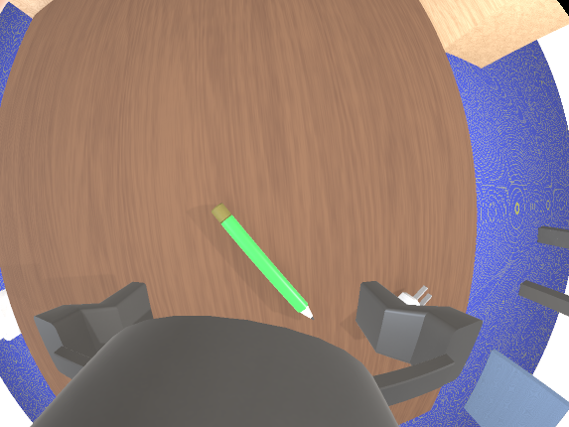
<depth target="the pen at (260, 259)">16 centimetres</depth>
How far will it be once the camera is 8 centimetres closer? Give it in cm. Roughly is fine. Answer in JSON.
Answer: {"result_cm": 8}
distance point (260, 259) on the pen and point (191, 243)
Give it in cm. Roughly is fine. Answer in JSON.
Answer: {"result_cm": 6}
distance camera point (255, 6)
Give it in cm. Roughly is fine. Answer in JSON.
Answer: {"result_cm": 16}
